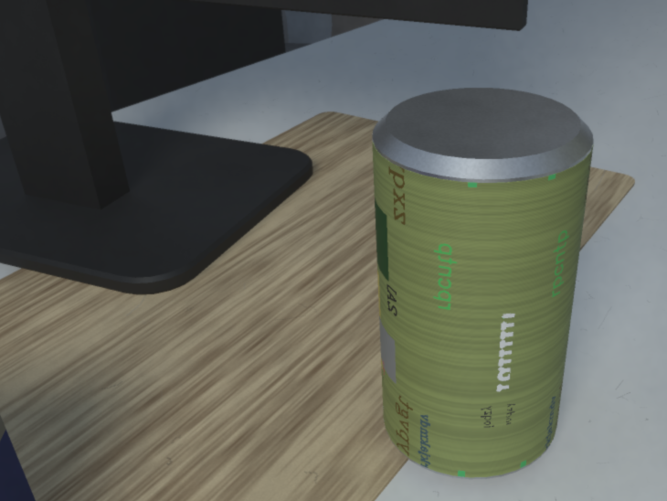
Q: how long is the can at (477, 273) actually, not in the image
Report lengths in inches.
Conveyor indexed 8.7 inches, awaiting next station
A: 5.2 inches
